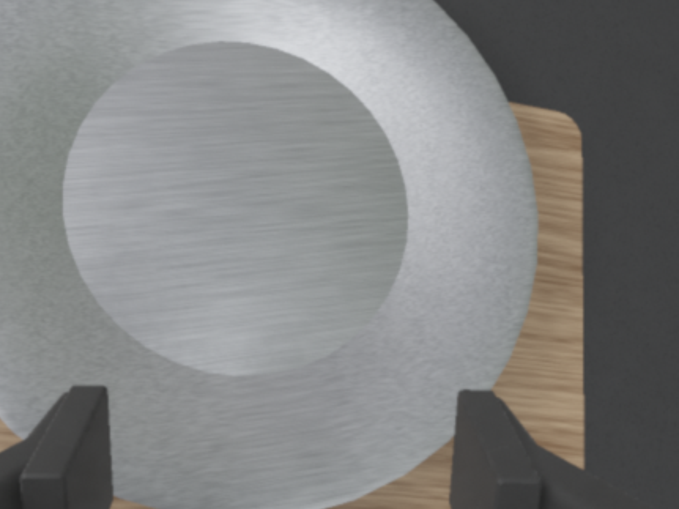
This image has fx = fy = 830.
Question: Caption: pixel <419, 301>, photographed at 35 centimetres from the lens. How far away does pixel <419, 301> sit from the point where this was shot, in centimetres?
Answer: 35 centimetres

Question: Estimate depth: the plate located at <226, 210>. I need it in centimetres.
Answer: about 34 centimetres

